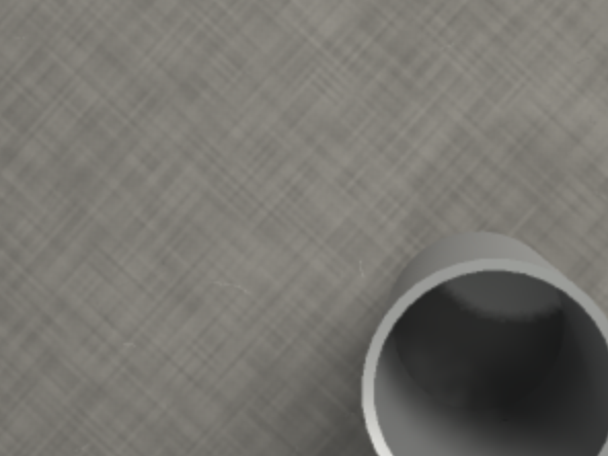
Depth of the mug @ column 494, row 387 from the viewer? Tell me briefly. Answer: I'd say 347 mm.
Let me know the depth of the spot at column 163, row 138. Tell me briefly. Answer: Maybe 363 mm.
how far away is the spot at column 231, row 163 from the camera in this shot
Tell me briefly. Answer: Somewhere near 360 mm.
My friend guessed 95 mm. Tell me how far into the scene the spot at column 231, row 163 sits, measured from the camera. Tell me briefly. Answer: Its depth is about 360 mm.
